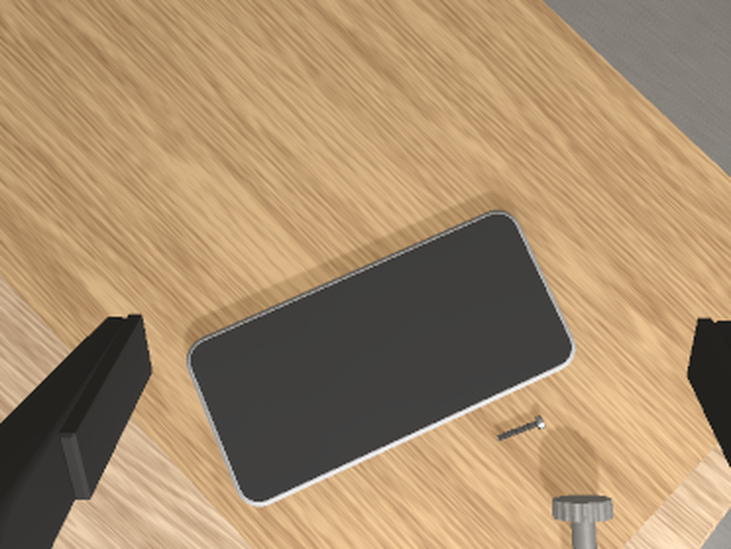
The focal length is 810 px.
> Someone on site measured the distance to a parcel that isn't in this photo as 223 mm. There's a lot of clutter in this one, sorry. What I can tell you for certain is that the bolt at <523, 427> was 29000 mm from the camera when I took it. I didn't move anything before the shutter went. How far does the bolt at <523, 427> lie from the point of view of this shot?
29000 mm can't be right. It looks like about 340 mm.
